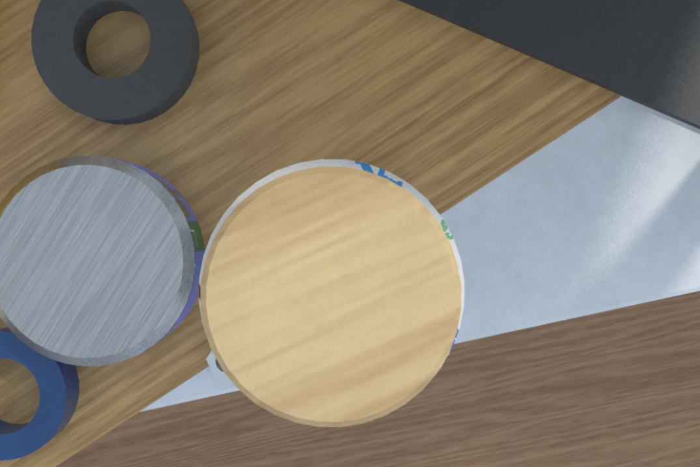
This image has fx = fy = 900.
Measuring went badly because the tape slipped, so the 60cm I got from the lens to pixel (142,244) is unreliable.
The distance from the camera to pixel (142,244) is 36cm.
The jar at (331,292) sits 26cm from the camera.
